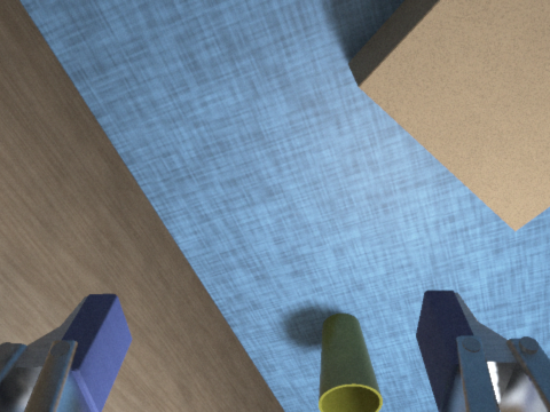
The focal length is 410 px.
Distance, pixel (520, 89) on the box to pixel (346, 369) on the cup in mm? Roughly 309 millimetres.
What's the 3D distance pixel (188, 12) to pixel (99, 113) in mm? Roughly 125 millimetres.
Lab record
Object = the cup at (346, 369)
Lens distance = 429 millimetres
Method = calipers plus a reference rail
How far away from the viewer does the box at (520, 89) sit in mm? Roughly 285 millimetres.
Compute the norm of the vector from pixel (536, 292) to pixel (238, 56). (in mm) Roughly 432 millimetres.
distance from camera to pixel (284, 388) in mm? Roughly 590 millimetres.
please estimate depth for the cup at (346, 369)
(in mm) 429 millimetres.
